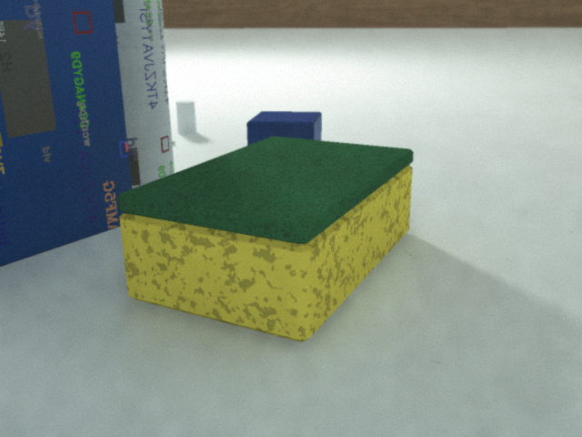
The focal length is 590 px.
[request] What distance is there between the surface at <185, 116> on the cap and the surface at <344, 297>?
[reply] 0.323 m.
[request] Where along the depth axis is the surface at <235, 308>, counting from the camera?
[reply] 0.186 m.
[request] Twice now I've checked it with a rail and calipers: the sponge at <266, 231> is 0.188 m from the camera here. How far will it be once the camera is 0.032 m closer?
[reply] 0.156 m.
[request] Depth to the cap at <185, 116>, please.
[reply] 0.532 m.
